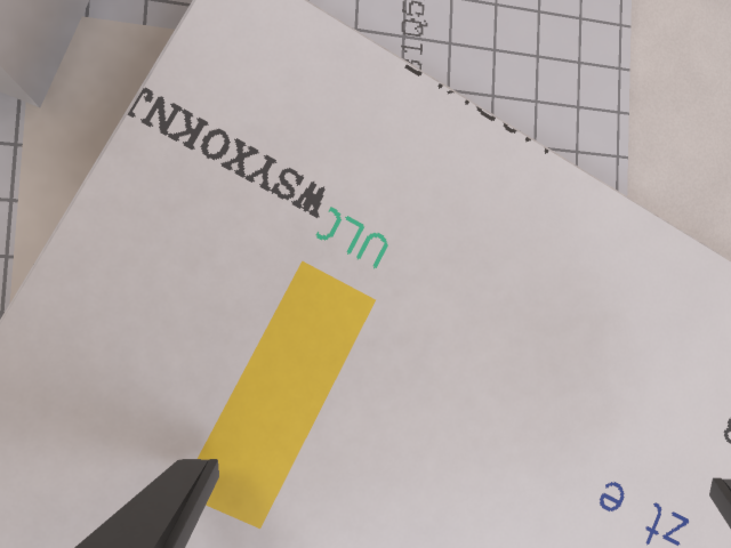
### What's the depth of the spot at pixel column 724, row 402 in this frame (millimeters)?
Depth: 166mm.

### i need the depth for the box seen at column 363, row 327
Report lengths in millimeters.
I'd estimate 149mm.

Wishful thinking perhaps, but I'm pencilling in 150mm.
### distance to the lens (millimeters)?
Its depth is about 149mm.

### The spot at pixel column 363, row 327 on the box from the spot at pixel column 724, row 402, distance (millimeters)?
Approximately 97mm.

